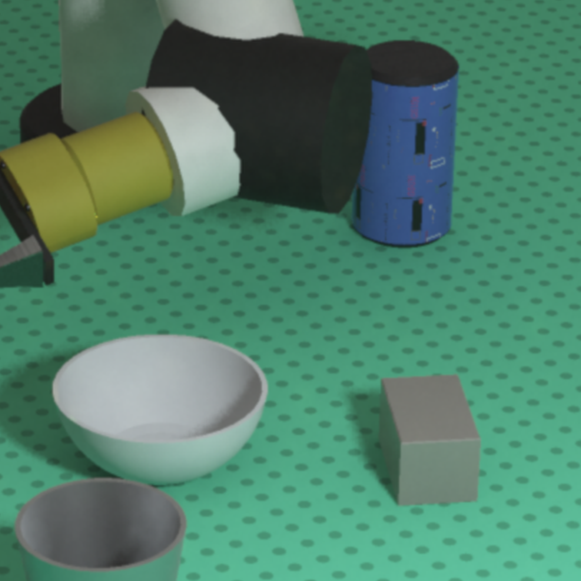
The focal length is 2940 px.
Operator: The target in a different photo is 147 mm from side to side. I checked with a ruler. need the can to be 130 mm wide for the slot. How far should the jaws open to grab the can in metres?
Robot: 0.06 meters
